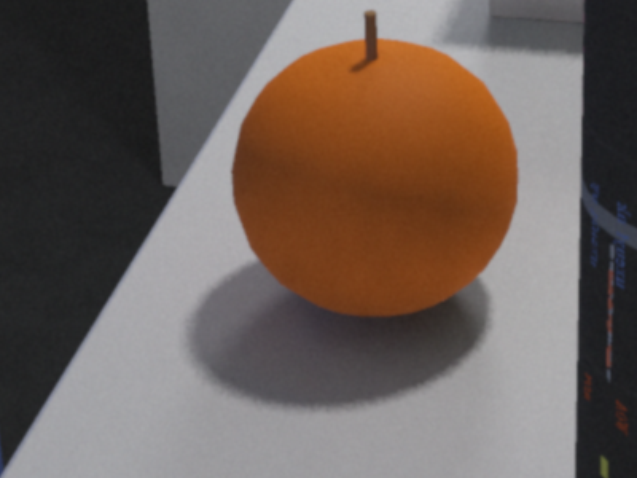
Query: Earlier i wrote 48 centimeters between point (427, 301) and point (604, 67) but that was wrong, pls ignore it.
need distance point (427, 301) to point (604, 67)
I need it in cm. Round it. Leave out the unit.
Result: 11
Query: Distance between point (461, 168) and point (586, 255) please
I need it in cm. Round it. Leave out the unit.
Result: 7
